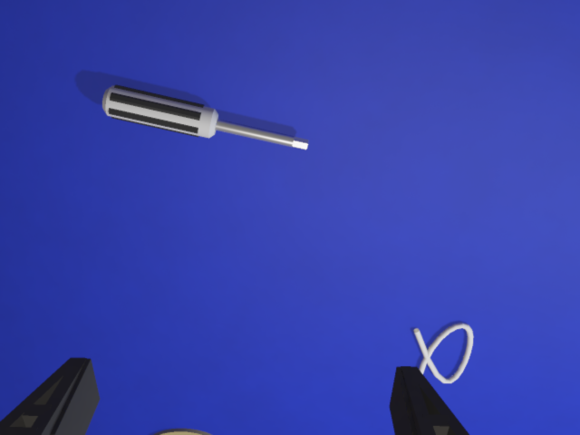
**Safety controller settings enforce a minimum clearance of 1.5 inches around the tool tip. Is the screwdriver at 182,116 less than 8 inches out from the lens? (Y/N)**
N

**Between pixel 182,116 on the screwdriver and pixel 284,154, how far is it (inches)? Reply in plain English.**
Roughly 2.9 inches in a straight line.

